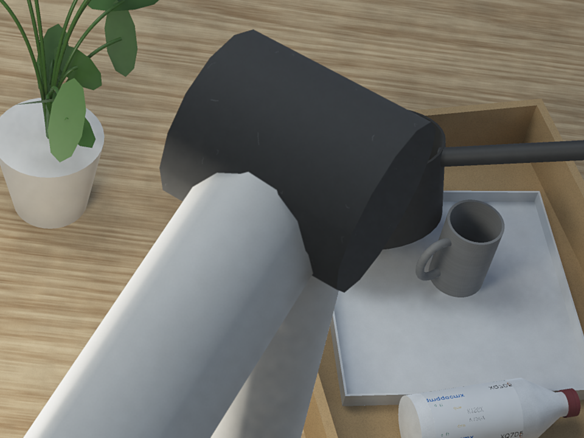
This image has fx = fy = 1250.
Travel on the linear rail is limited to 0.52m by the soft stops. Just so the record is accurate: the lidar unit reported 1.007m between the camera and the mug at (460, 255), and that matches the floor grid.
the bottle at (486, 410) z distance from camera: 0.922m.
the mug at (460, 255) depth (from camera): 1.007m.
